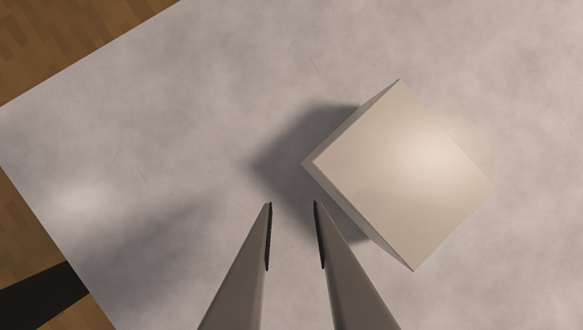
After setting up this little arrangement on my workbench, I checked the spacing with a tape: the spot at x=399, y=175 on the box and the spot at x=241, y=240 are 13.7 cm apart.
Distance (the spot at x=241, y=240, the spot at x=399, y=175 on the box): 13.7 cm.
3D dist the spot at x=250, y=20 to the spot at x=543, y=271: 35.6 cm.
